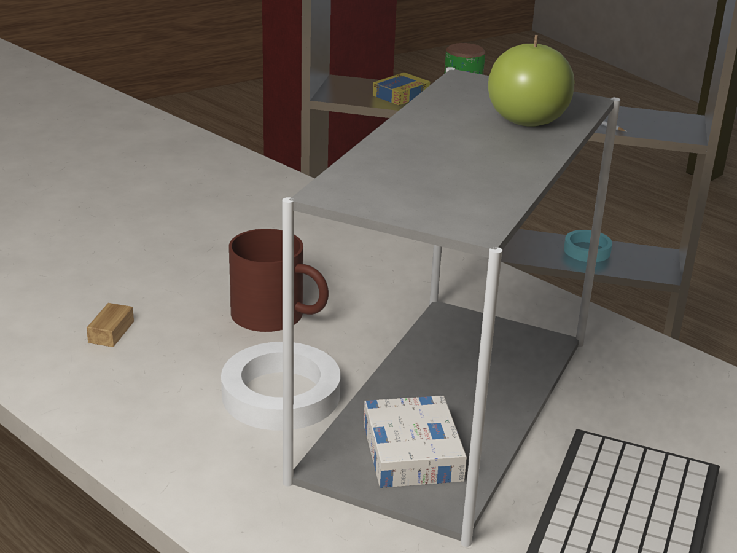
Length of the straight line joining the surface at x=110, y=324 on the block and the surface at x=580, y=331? about 48.4 cm
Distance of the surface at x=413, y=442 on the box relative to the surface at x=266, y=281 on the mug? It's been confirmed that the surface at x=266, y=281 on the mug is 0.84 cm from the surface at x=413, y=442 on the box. About 27.1 cm, going by the photo. Is 0.84 cm a typo?
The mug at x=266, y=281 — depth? about 118.9 cm
